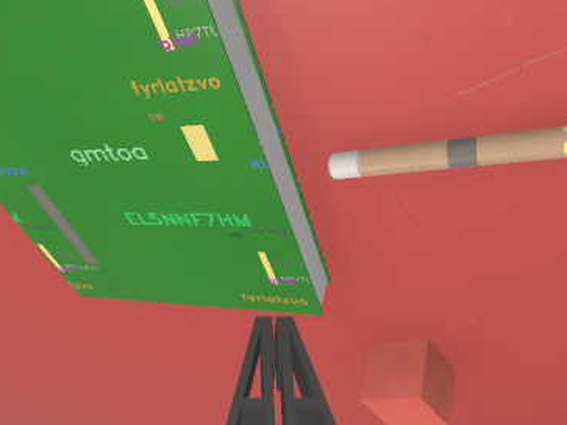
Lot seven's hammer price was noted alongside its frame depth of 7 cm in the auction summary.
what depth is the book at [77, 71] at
Looks like 20 cm.
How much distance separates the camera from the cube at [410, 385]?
About 30 cm from the camera.
